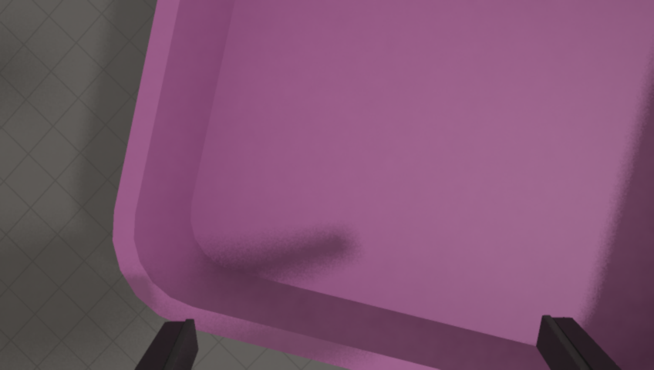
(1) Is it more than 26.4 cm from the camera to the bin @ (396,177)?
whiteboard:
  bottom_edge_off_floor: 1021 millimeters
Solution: no
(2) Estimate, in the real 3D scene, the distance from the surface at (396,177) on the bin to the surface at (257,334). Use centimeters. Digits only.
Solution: 8.4
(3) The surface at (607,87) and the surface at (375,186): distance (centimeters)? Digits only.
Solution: 9.9
